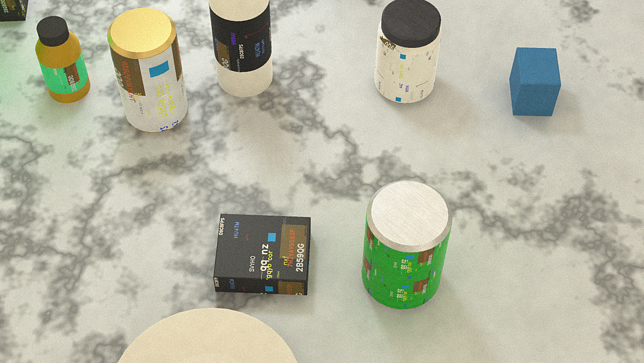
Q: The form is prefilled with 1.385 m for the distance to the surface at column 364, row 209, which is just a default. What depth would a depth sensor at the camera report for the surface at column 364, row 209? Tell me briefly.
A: I'd estimate 1.014 m.
